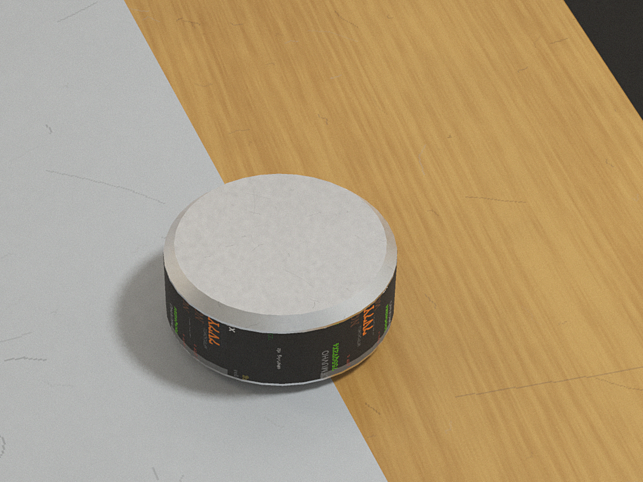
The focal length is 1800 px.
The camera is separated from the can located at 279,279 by 637 mm.
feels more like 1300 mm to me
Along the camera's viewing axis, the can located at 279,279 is 637 mm out.
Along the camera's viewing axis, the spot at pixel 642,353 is 662 mm out.
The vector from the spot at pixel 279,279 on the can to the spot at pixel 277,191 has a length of 48 mm.
